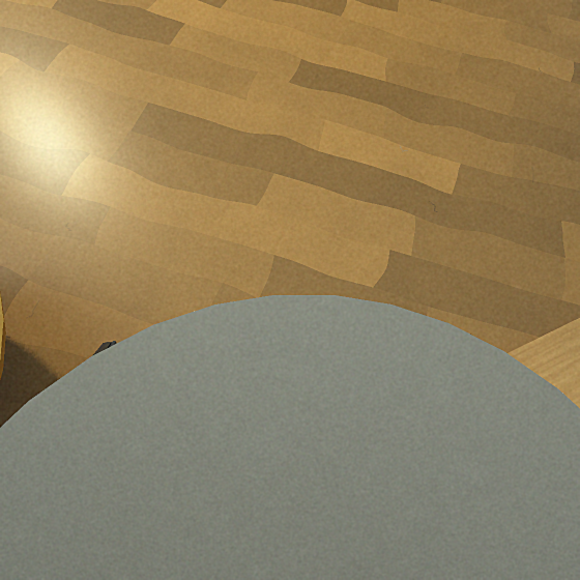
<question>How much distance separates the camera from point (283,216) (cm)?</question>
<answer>about 20 centimetres</answer>
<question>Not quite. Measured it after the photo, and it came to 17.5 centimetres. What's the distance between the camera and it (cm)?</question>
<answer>17.5 centimetres</answer>
